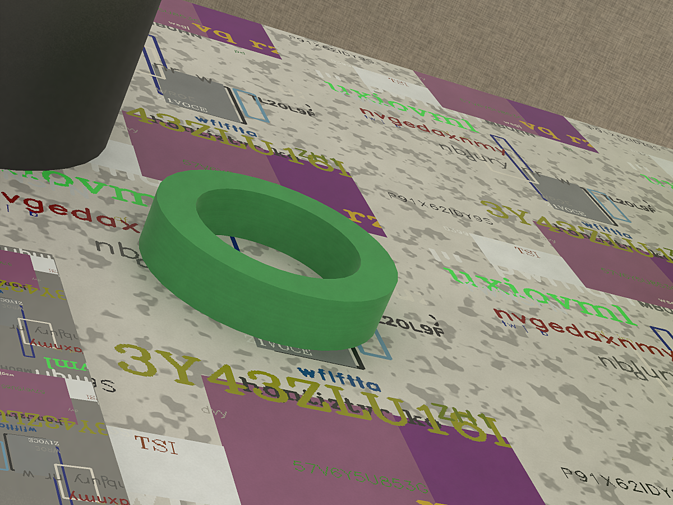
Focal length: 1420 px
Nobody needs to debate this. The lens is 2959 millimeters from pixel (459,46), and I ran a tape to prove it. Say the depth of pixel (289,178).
approximately 641 millimeters
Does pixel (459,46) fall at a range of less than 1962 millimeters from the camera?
no
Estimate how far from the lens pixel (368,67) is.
approximately 863 millimeters
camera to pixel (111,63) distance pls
approximately 544 millimeters
